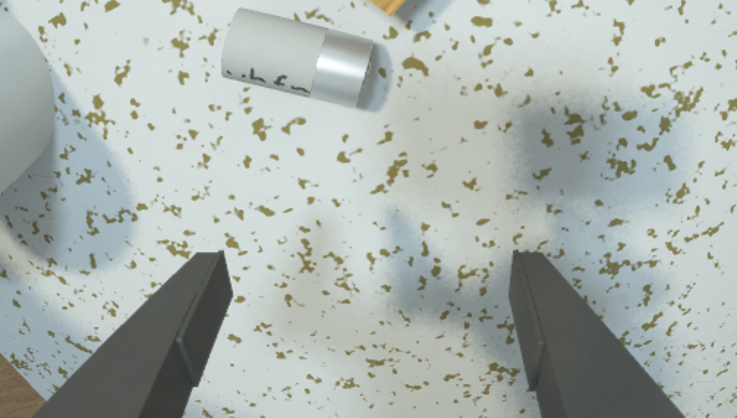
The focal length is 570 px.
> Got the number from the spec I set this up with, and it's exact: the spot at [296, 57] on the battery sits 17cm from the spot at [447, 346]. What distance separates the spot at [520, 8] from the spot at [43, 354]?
32.2cm
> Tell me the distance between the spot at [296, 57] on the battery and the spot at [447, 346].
17cm
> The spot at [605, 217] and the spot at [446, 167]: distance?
7.9cm
